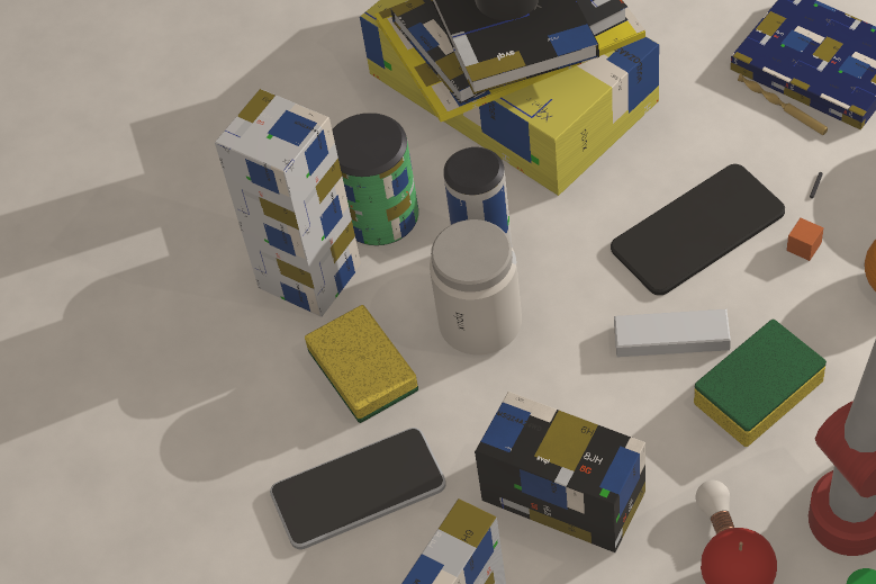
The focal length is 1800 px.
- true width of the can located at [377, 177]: 0.06 meters
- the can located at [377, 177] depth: 1.6 meters
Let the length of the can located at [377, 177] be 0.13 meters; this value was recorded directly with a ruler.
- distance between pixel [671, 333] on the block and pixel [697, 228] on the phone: 0.13 meters
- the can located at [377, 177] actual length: 0.13 meters
